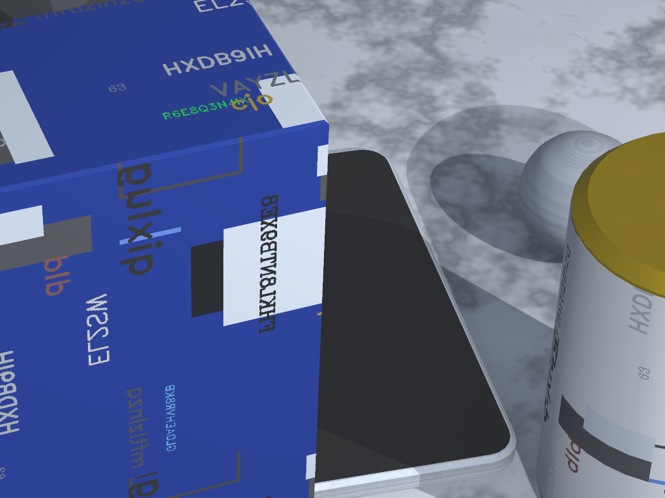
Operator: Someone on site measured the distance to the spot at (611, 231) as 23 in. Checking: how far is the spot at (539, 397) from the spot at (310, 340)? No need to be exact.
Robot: Measured in 3D, the distance from the spot at (539, 397) to the spot at (310, 340) is 8 in.
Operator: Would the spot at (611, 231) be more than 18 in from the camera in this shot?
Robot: yes
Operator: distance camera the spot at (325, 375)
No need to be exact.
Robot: The spot at (325, 375) sits 27 in from the camera.
